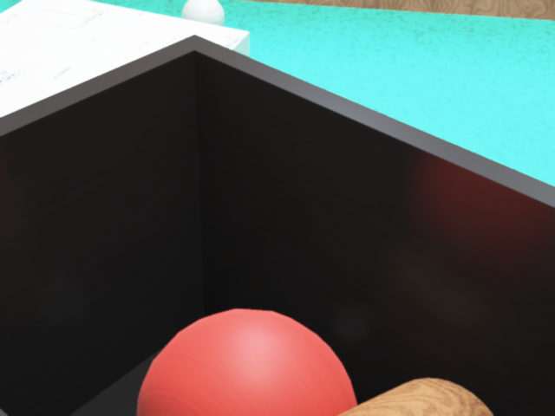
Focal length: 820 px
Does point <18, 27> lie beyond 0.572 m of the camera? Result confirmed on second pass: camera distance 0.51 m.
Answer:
No
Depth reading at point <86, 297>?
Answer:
0.303 m
